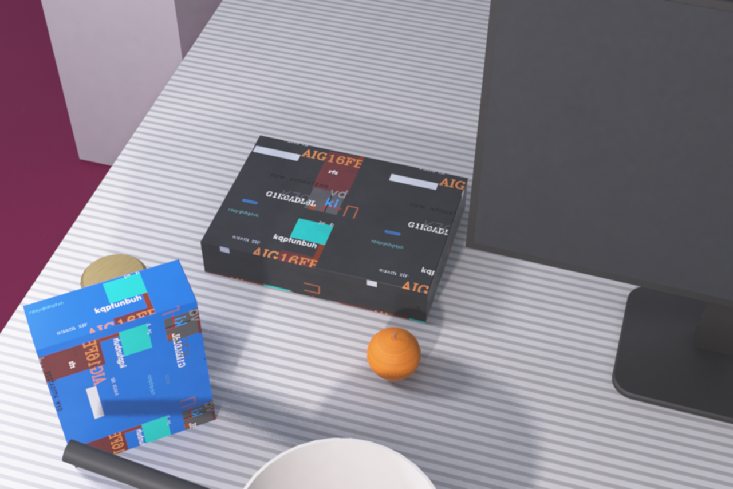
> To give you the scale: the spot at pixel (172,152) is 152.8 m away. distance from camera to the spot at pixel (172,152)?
It looks closer to 152.8 centimetres, so I'd double-check that 152.8 m.
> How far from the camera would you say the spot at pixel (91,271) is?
About 122.7 centimetres.
